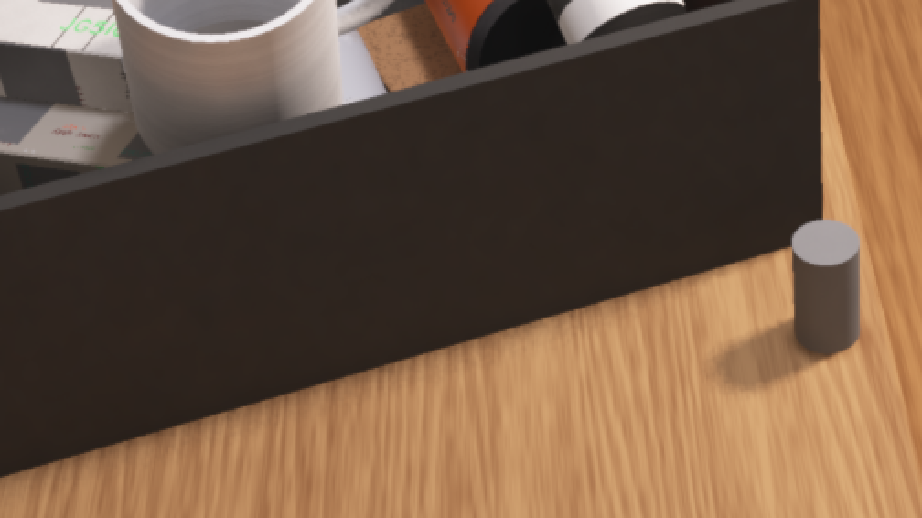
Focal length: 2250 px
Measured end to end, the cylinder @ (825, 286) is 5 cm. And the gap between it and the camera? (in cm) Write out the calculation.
Actual span = 5.0 cm (as stated)
Opposite edges: (825, 220), (825, 352)
Span in the image = 352 - 220 = 132 px
Depth = focal length · actual span / span in the image = 2250 · 5.0 / 132 = 85.2 cm
